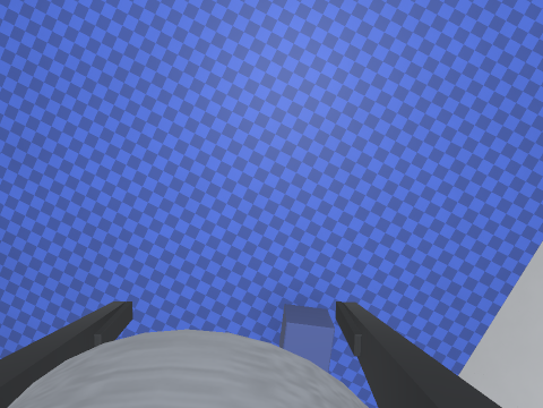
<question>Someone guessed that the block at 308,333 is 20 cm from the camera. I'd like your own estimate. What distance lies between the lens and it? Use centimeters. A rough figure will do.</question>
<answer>The camera is 29 cm from the block at 308,333.</answer>
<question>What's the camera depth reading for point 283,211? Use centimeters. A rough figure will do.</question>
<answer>I'd say 32 cm.</answer>
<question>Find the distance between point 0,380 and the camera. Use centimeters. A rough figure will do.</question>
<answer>7 cm or so.</answer>
